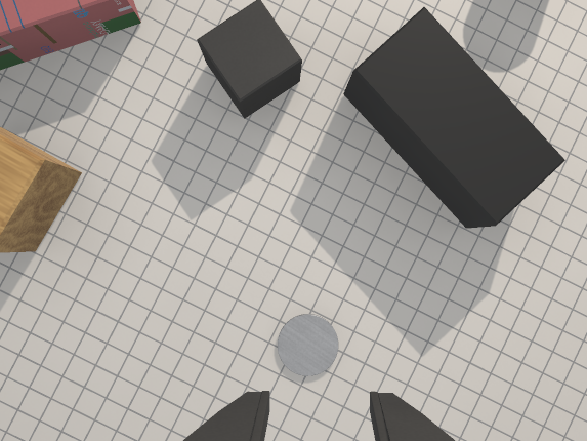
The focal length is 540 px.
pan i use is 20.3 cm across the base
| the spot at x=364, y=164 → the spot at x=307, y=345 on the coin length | 7.5 cm |
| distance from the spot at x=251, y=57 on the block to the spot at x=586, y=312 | 16.5 cm |
